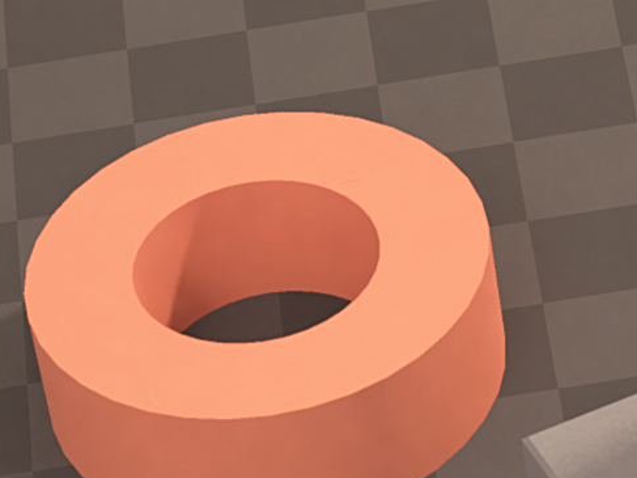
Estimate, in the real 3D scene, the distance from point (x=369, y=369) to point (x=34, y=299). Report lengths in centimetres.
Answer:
4.7 cm
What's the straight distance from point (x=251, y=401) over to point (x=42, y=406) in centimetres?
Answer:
4.4 cm
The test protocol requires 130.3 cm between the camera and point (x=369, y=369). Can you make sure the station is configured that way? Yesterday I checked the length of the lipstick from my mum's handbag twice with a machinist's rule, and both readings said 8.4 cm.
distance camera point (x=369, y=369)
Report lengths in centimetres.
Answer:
64.7 cm
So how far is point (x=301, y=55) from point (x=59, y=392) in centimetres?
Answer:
8.7 cm
